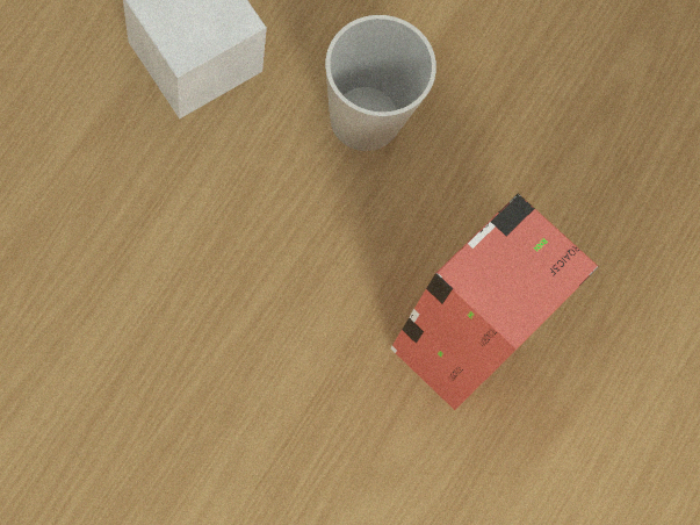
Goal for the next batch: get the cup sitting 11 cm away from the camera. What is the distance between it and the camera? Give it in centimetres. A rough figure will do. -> 91 cm, roughly.
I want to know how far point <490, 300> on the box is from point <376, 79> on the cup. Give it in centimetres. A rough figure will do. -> roughly 28 cm
